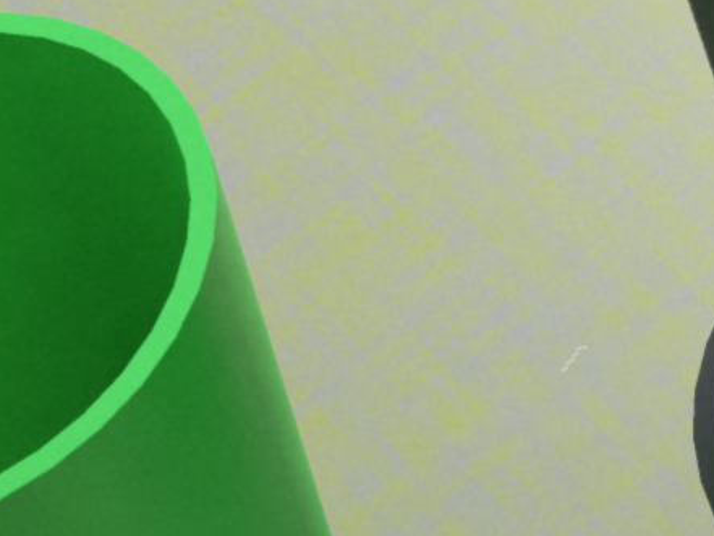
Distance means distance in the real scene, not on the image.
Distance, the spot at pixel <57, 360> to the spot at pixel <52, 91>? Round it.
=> approx. 0.05 metres
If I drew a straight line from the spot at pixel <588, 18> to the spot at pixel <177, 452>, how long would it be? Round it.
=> approx. 0.16 metres
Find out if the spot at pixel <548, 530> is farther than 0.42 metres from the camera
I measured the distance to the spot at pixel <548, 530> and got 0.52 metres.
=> yes
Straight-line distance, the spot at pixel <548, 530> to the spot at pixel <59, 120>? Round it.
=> approx. 0.1 metres
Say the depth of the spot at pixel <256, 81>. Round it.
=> approx. 0.59 metres
